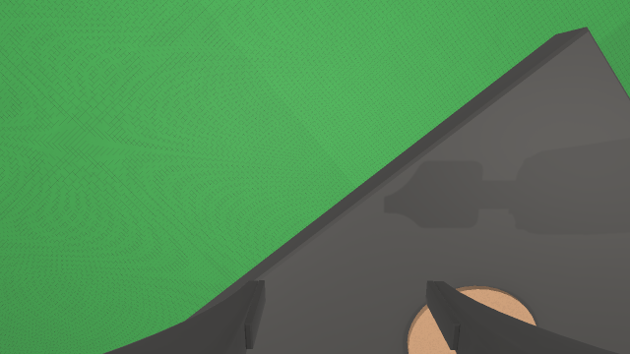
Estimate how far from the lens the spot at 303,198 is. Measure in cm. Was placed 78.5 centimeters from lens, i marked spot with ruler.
78.5
